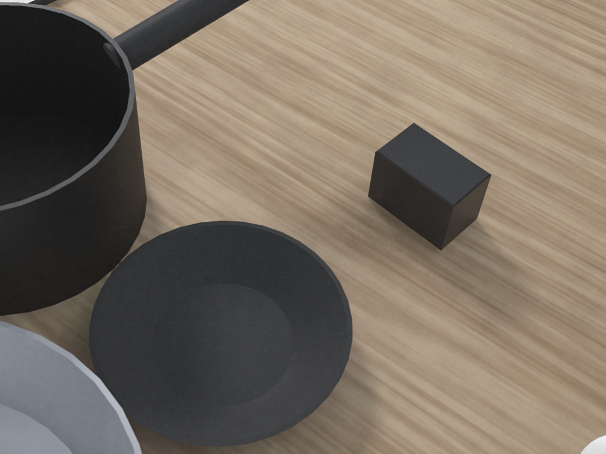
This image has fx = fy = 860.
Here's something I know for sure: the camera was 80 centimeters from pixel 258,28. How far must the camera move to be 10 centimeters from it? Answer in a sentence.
Going by the figure you gave, it's 70 centimeters.
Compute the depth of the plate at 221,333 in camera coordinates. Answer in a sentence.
The depth at the plate at 221,333 is 59 centimeters.
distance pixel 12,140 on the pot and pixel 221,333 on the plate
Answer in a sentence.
The 3D distance between pixel 12,140 on the pot and pixel 221,333 on the plate comes to 25.1 centimeters.
